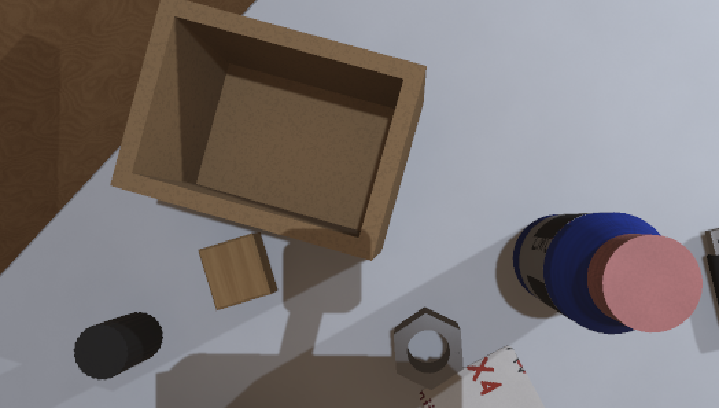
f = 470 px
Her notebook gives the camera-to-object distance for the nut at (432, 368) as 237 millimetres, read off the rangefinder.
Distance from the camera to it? 237 millimetres
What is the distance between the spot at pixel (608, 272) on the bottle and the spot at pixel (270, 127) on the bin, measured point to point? 183 millimetres
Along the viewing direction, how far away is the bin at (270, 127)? 260 millimetres
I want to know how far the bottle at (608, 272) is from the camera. 145 millimetres
